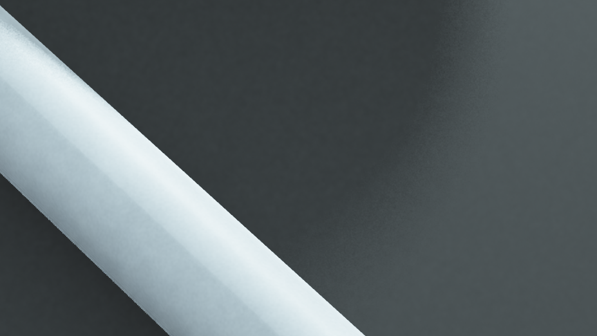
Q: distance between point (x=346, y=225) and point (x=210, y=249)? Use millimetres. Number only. 46
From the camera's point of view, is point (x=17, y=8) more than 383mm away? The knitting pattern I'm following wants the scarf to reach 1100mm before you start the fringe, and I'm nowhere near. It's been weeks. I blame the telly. yep
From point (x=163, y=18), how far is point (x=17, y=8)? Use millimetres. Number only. 33
